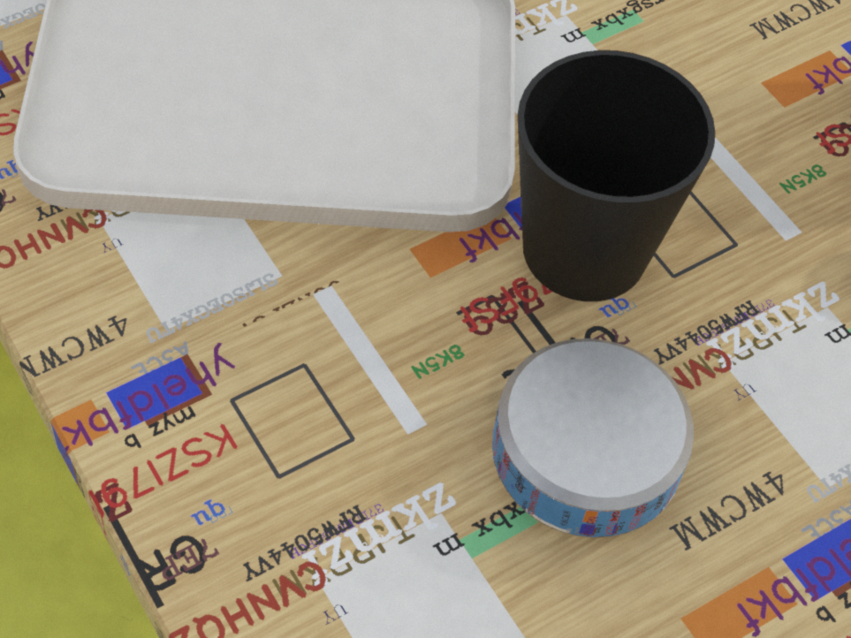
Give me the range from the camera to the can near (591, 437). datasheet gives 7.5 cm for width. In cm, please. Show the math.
Physical size ~ 7.5 cm (your figure)
Endpoints: (500, 400), (681, 475)
Size in the image = sqrt((681 - 500)**2 + (475 - 400)**2) = 196 px
Focal length ~ 1600 px
Distance = focal length * physical size / size in the image = 1600 * 7.5 / 196 = 61.2 cm
